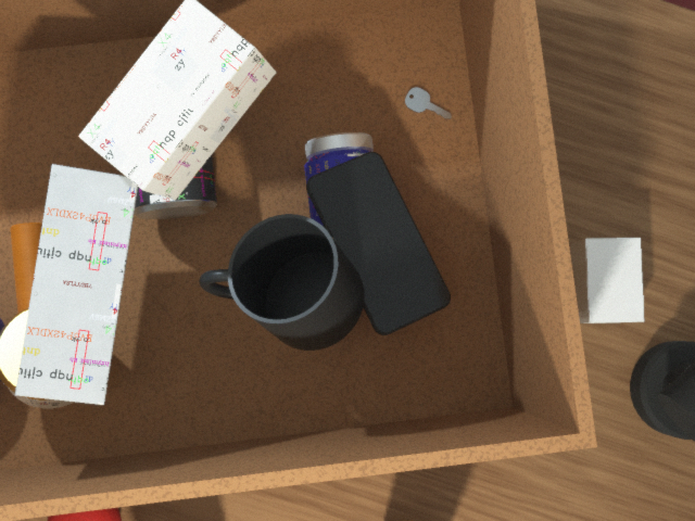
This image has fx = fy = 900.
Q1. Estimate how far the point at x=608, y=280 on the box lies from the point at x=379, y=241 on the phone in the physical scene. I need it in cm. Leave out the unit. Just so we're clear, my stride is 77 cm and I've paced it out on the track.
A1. 20.5

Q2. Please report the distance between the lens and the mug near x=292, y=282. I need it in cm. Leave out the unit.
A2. 74.7

